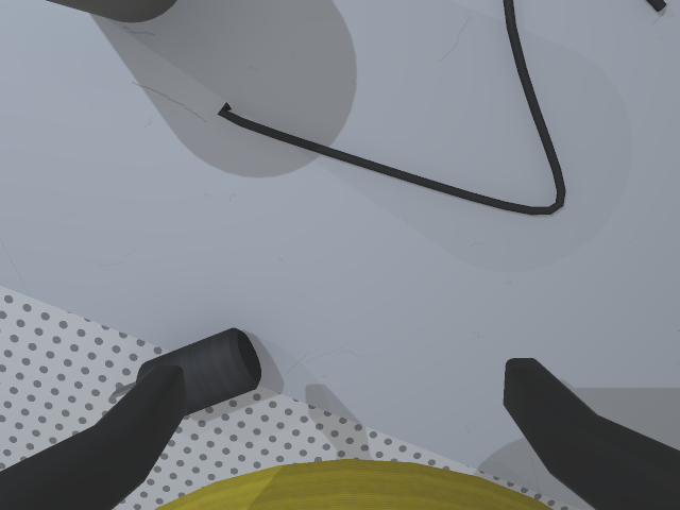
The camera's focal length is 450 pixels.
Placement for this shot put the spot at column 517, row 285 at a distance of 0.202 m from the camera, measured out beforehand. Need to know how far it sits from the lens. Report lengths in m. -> 0.202 m
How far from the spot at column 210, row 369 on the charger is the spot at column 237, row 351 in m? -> Roughly 0.013 m
